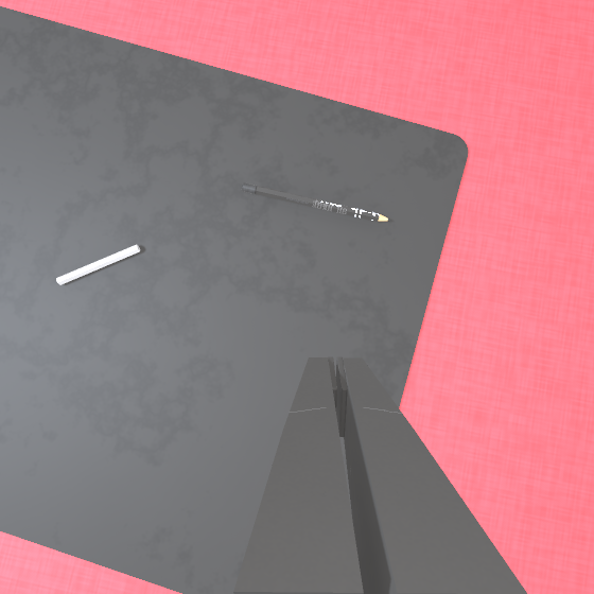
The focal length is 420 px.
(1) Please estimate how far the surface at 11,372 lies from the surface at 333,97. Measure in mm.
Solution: 365
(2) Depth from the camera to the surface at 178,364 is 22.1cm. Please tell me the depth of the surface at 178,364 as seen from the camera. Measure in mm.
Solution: 221
